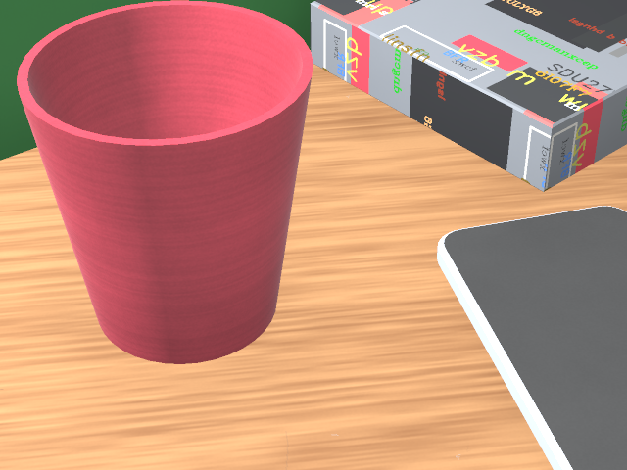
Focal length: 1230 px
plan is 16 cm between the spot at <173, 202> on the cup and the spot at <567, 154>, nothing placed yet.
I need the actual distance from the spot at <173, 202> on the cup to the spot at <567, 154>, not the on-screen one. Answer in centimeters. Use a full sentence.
Measured point to point, the spot at <173, 202> on the cup and the spot at <567, 154> are 17.7 cm apart.

